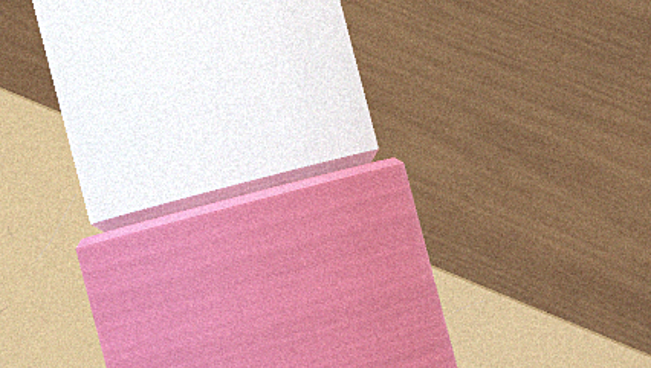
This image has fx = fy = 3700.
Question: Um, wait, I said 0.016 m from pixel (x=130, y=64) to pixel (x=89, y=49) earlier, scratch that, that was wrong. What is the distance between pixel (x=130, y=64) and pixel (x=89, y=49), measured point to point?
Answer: 0.012 m or so.

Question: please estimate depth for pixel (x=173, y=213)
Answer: Approximately 0.878 m.

